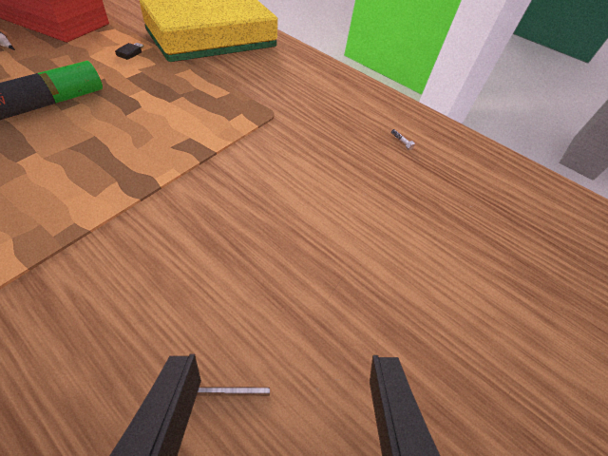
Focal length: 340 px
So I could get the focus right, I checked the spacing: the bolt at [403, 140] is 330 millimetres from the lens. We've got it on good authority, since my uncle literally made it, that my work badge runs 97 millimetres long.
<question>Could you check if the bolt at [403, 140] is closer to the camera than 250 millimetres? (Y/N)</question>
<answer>N.</answer>
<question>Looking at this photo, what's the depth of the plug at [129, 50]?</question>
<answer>~366 millimetres.</answer>
